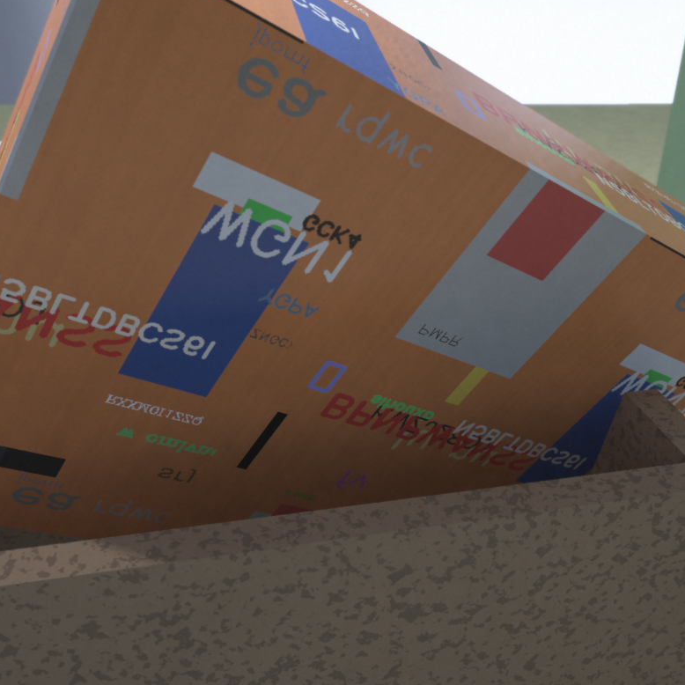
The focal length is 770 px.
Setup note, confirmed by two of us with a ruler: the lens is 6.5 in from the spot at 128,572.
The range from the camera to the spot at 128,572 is 6.5 in.
